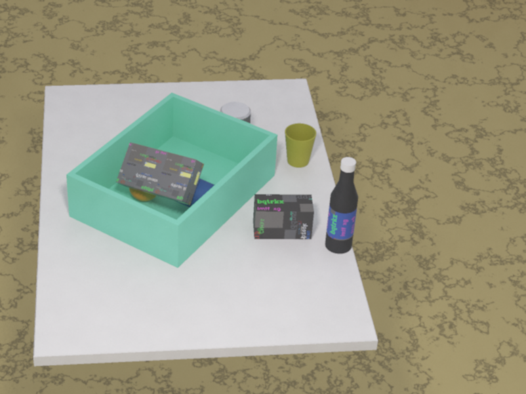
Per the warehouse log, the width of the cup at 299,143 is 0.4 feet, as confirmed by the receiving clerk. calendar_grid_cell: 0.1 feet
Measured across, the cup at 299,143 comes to 0.4 feet.
